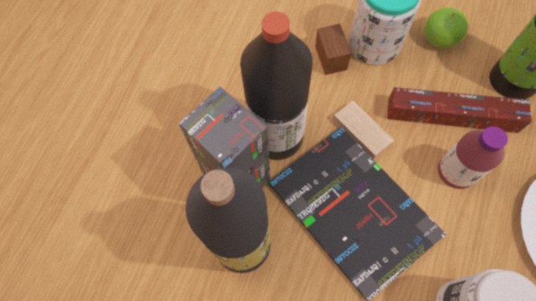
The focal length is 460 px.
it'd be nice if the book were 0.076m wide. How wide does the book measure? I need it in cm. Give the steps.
Depth ≈ 69.1 cm
Opposite edges: (317, 242), (391, 179)
Span in the image = sqrt((391 - 317)^2 + (242 - 179)^2) = 97 px
Real span = depth * span in the image / focal length = 69.1 * 97 / 460 = 14.6 cm
